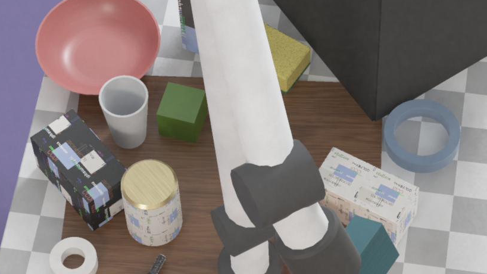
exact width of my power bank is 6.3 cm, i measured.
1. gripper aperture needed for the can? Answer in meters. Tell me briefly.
I'd put it at 0.07 meters.
